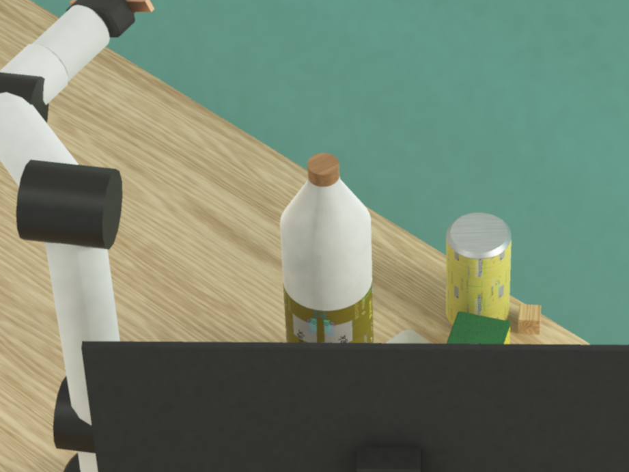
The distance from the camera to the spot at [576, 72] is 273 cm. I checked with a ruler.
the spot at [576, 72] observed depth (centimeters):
273
